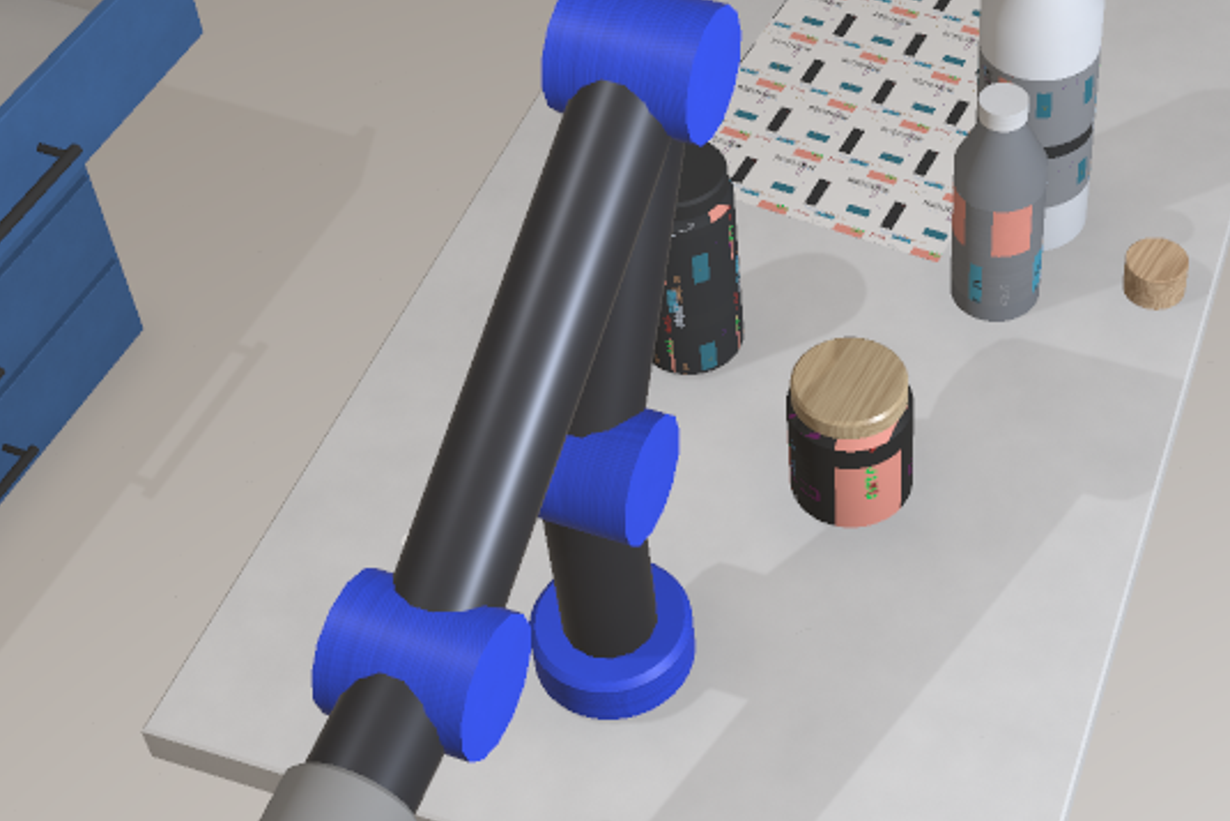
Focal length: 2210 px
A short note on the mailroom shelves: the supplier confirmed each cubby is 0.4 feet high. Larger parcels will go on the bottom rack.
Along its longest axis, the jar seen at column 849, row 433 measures 0.4 feet.
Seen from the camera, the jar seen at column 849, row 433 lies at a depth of 4.1 feet.
